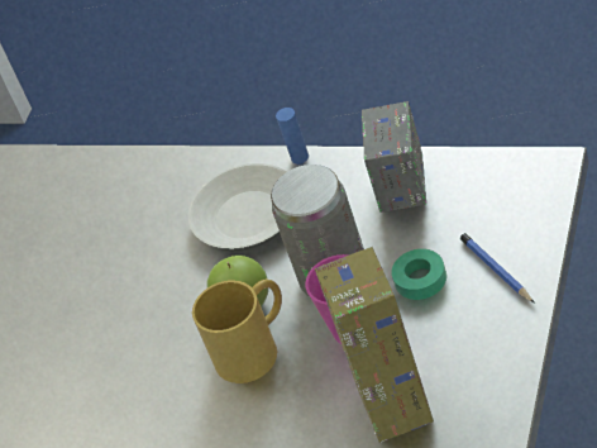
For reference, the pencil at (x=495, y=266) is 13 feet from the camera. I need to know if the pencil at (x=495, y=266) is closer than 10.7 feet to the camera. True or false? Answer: false
